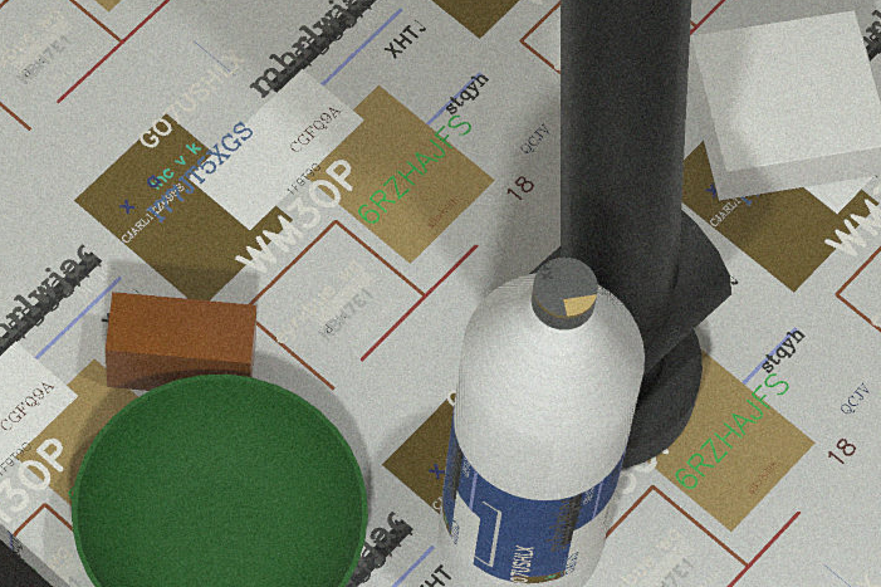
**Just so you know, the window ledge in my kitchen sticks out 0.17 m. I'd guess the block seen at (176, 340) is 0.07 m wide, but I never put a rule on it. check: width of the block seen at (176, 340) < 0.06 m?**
yep

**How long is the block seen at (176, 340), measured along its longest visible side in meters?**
approximately 0.08 m

